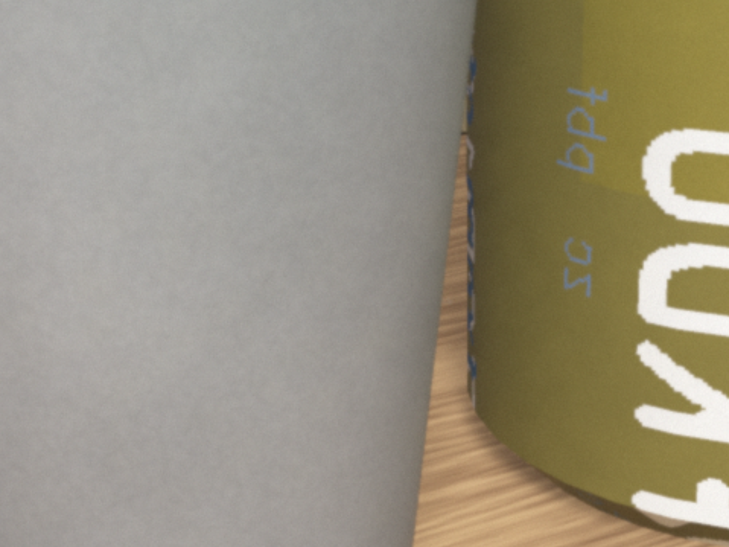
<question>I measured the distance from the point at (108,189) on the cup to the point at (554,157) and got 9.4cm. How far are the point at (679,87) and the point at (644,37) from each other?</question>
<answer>0.7cm</answer>
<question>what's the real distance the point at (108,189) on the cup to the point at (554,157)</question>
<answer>9.4cm</answer>
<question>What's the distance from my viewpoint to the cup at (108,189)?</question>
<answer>19.4cm</answer>
